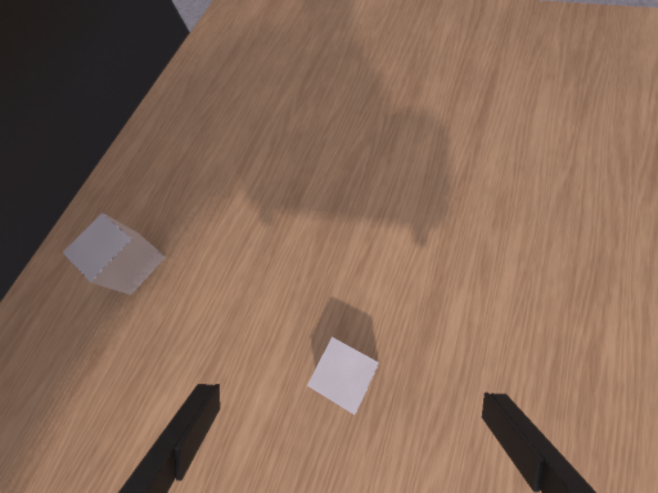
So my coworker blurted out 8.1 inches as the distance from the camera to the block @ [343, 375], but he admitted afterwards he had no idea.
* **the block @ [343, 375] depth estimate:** 8.5 inches
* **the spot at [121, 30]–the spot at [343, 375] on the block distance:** 24.5 inches
